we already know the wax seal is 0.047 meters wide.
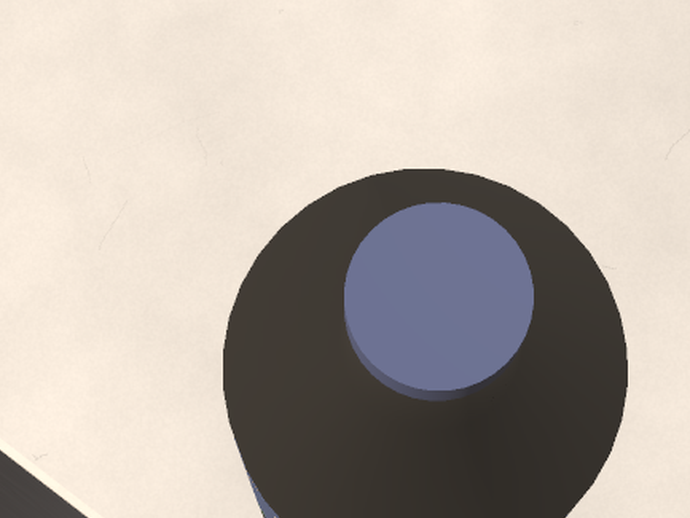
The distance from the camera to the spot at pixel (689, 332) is 0.921 meters.
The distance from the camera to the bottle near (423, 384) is 0.617 meters.
